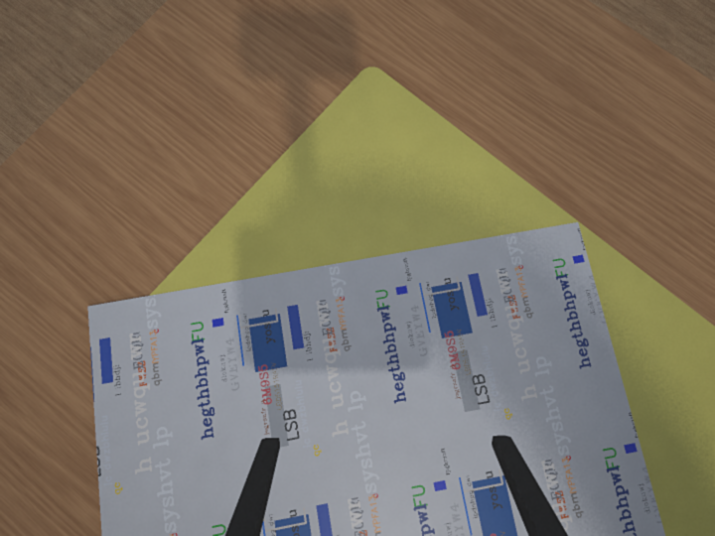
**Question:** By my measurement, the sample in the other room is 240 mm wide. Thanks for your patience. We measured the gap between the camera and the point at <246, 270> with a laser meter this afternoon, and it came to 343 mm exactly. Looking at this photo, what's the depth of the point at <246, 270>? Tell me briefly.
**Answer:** The depth is 343 mm.

